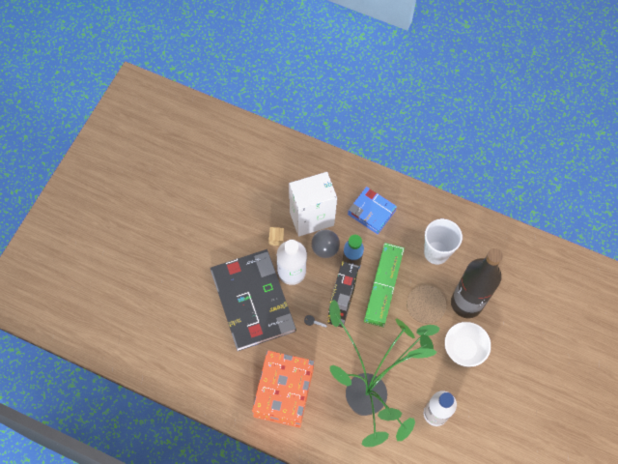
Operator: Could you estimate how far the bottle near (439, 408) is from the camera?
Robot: 1.75 metres
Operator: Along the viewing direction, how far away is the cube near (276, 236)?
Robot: 1.99 metres
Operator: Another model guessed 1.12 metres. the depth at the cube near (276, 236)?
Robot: 1.99 metres
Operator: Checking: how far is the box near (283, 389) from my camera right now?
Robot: 1.8 metres
